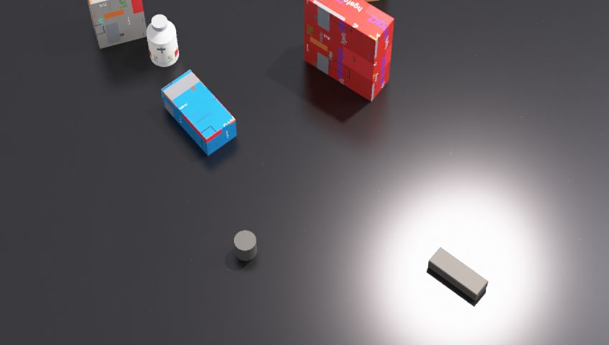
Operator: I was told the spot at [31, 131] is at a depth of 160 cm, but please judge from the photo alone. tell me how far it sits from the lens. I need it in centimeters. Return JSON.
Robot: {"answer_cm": 294}
